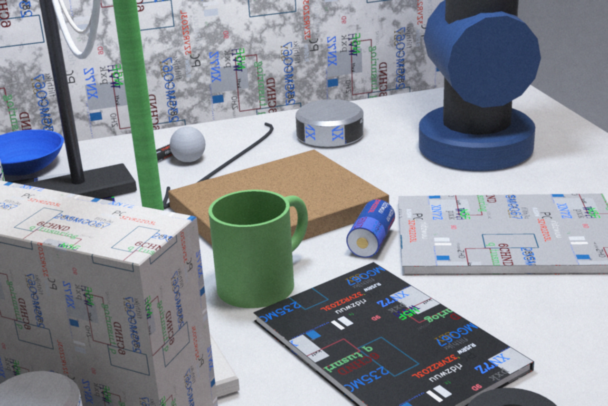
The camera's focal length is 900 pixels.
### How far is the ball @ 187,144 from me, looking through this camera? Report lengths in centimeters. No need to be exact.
I'd say 106 centimetres.

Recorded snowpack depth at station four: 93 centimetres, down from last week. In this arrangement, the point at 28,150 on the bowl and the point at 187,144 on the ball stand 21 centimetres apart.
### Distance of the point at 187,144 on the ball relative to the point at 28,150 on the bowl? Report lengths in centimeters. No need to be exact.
The answer is 21 centimetres.

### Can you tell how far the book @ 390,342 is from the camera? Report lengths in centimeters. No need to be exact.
Depth: 71 centimetres.

